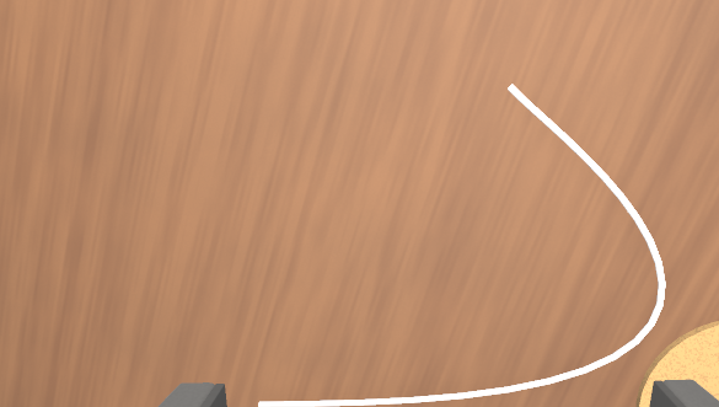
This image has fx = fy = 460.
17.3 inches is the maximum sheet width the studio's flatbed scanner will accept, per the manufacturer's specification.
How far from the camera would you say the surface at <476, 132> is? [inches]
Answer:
8.3
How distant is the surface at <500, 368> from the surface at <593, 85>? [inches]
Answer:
5.7
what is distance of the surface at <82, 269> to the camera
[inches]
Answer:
10.6
